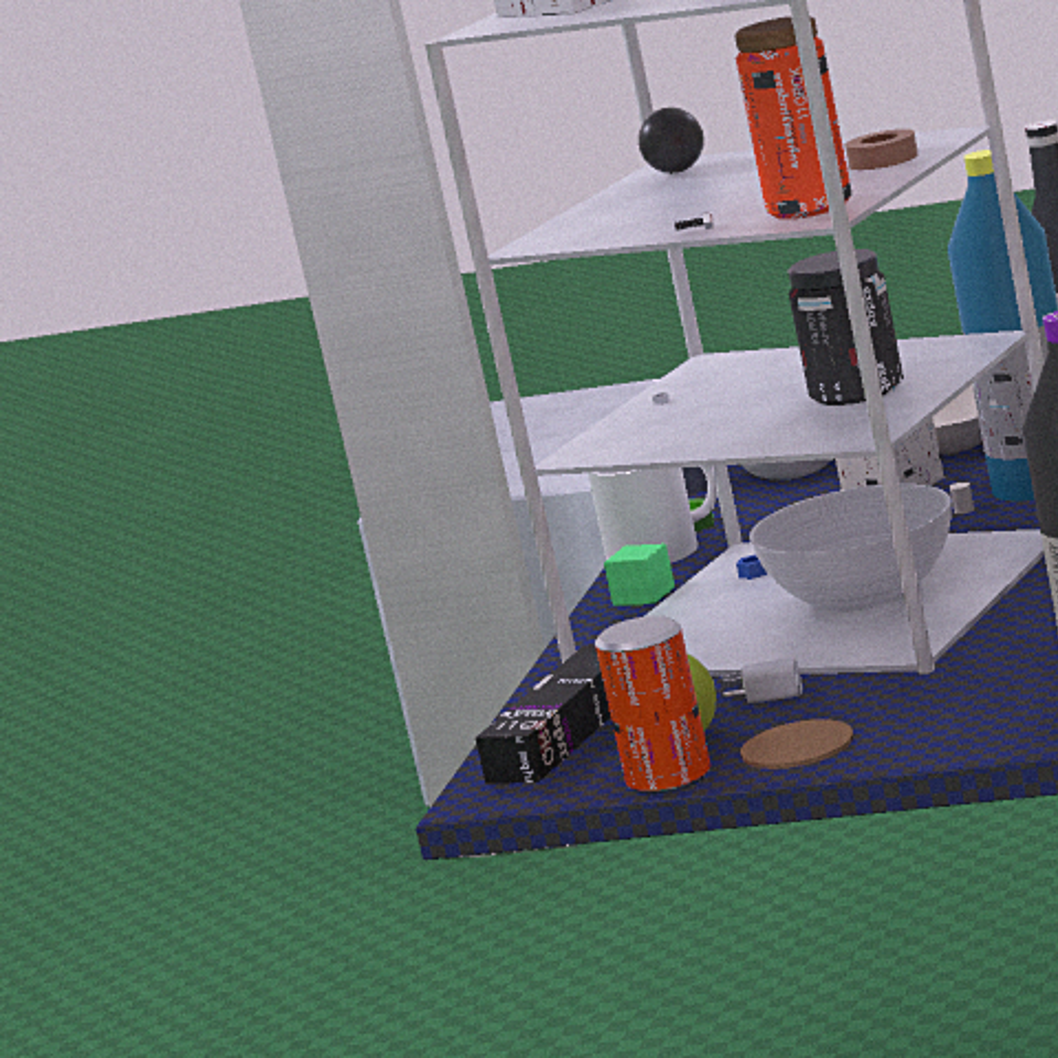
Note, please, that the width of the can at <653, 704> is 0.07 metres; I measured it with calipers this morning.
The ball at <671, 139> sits 3.43 metres from the camera.
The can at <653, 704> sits 3.01 metres from the camera.
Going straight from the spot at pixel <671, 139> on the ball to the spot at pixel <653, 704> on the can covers 0.66 metres.
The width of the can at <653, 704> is 0.07 metres.
